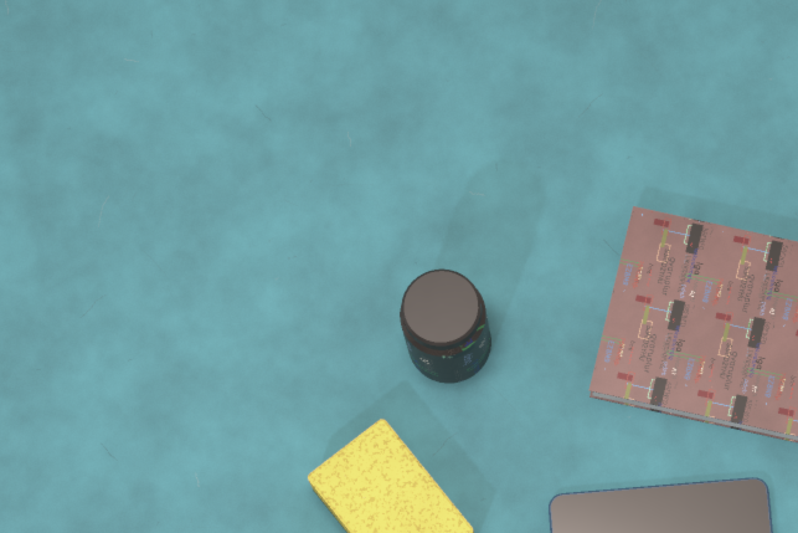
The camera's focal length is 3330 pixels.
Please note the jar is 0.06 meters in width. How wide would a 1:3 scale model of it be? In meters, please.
0.02 meters.
